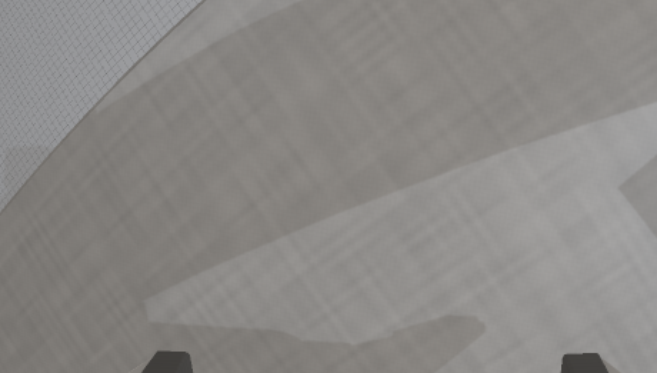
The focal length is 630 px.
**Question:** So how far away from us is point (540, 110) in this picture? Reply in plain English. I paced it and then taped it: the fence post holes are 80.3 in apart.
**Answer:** 6.3 in from the camera.

